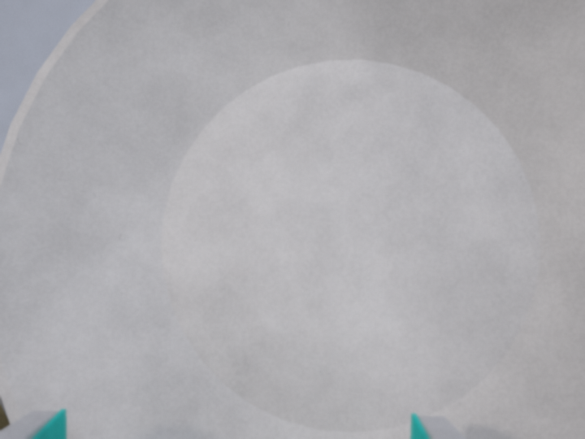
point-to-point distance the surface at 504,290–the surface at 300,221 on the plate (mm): 57
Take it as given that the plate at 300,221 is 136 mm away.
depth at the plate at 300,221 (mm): 136
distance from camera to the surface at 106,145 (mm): 138
